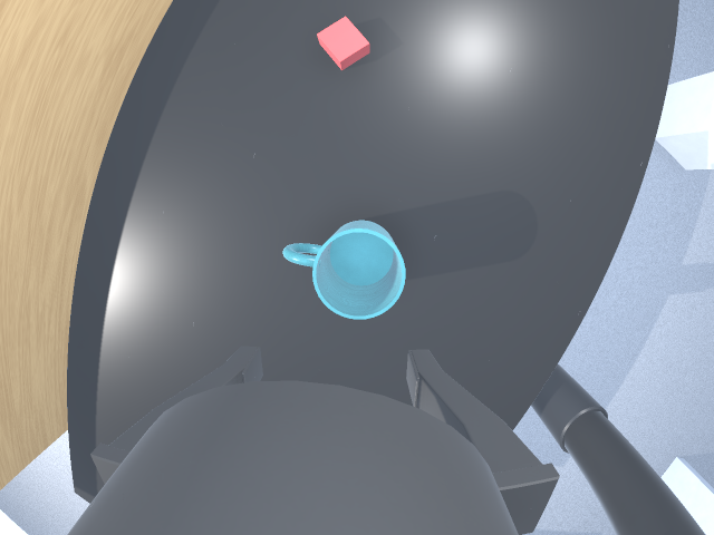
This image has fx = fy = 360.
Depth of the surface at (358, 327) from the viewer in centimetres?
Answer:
41.6 cm
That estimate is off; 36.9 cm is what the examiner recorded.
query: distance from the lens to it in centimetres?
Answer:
36.9 cm
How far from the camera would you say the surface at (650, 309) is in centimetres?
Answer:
102.9 cm
